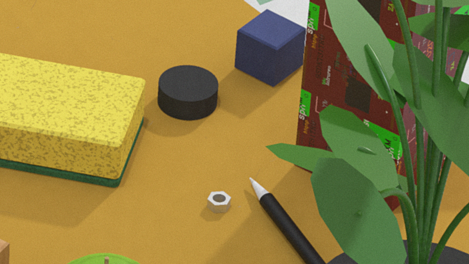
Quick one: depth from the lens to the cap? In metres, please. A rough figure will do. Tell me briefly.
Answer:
Roughly 2.1 m.
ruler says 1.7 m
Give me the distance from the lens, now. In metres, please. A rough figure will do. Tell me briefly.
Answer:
According to the information above, 1.7 m.
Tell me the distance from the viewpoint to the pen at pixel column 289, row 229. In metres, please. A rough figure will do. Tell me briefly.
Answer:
Depth: 1.6 m.
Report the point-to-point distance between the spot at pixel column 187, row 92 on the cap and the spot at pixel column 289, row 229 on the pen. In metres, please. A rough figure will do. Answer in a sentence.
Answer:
I get 0.1 m.
